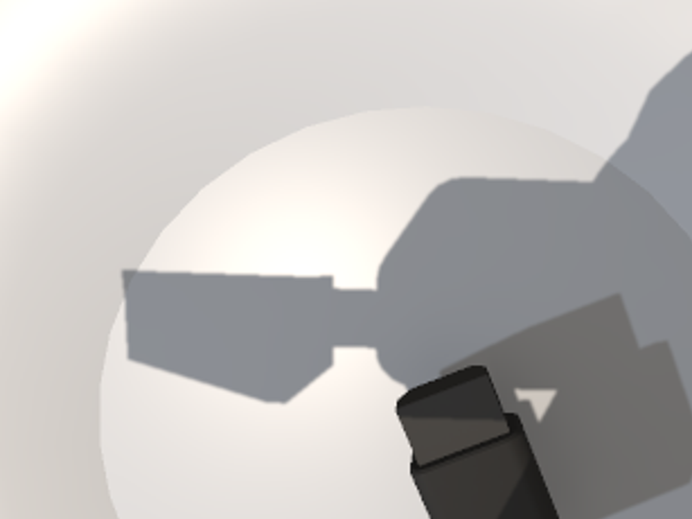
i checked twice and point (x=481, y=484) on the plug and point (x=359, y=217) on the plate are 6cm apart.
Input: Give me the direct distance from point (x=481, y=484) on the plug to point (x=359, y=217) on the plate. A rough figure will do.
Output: 6cm
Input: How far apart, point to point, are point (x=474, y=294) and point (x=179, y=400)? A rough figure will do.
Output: 7cm
